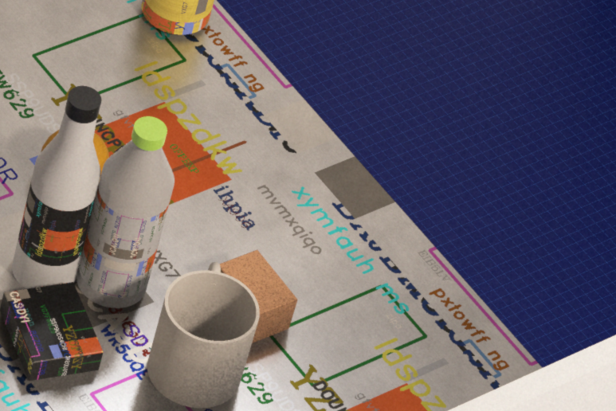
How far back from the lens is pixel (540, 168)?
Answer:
5.43 meters
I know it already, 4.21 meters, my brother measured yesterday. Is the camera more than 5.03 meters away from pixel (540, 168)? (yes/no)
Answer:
No
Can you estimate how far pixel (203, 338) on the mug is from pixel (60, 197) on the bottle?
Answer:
0.16 meters
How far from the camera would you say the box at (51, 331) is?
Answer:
2.94 meters
